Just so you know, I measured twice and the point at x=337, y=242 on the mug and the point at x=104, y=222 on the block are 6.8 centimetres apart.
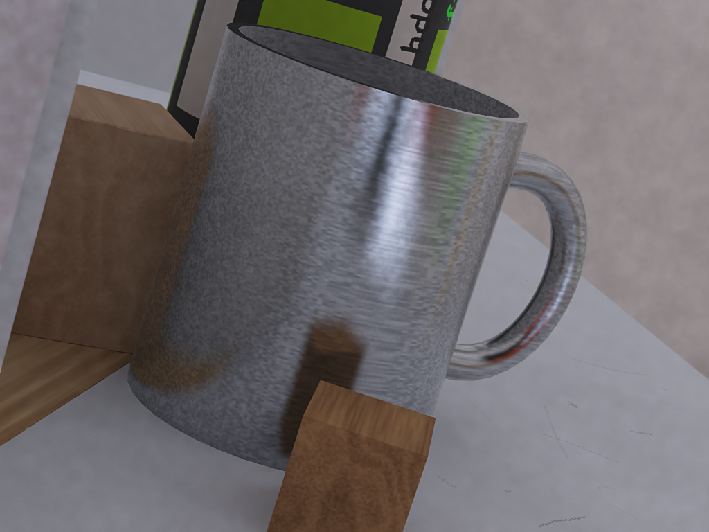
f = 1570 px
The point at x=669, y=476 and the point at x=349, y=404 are 13.6 centimetres apart.
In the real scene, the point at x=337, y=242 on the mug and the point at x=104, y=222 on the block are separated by 6.8 centimetres, point to point.
